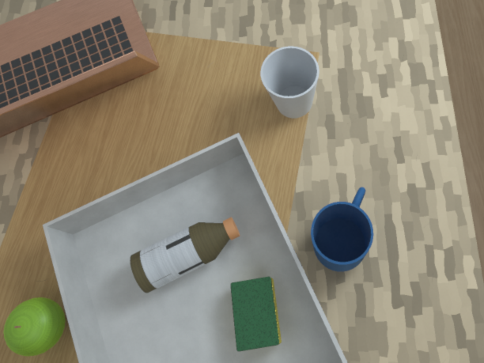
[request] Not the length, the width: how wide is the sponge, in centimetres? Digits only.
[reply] 5.8
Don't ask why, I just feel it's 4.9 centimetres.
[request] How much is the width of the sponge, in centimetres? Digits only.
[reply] 5.8
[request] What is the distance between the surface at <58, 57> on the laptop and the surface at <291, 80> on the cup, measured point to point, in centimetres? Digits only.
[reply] 41.9
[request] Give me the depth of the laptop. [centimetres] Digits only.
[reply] 82.5
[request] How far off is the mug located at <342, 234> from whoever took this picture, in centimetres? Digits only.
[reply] 68.6
